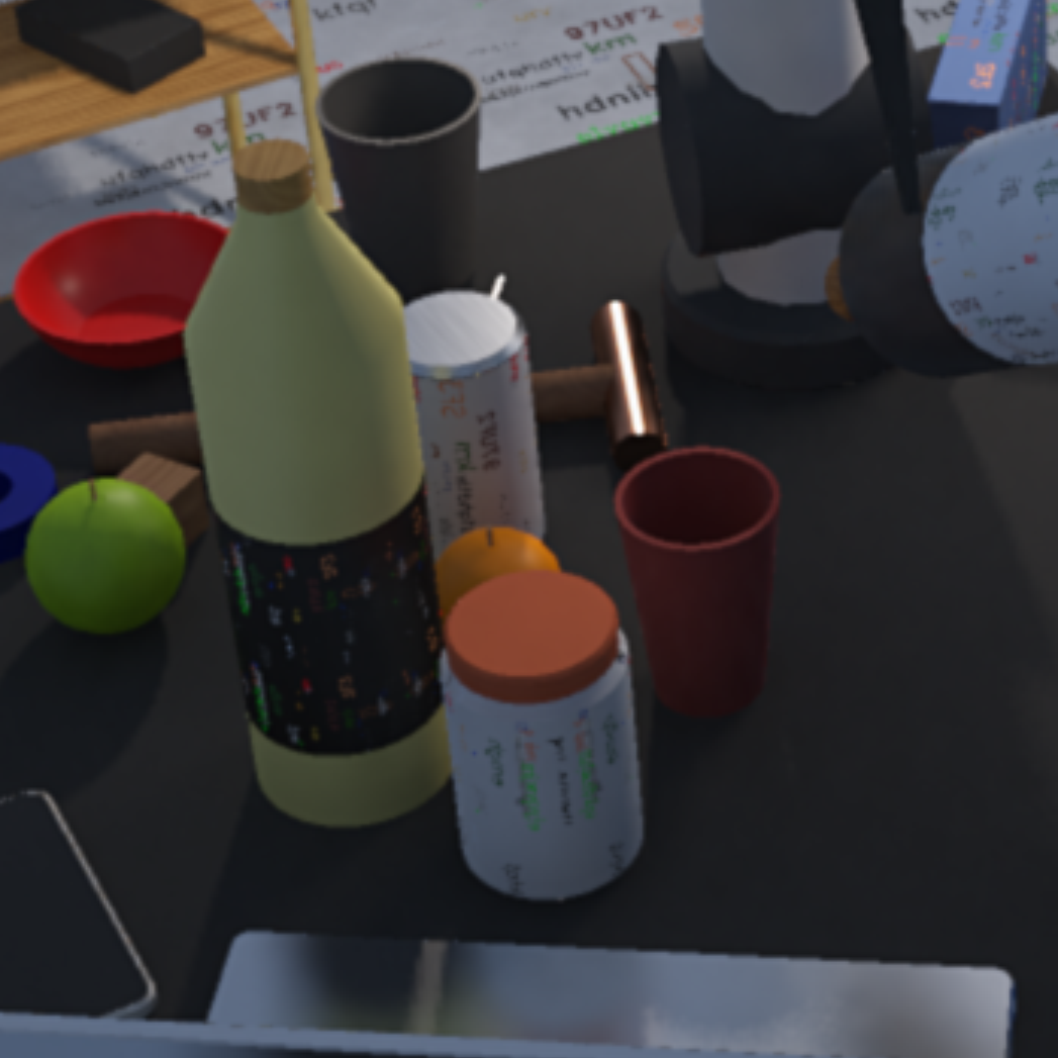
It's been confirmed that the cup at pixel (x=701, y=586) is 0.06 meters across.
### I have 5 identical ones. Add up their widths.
0.3 meters.

